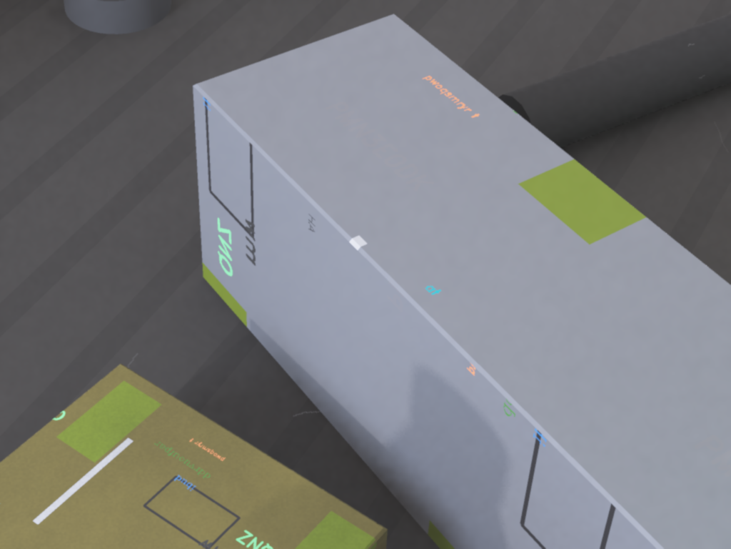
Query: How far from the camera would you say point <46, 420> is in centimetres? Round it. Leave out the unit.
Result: 41
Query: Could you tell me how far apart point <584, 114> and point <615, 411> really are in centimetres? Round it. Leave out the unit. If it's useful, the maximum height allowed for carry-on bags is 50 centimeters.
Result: 20
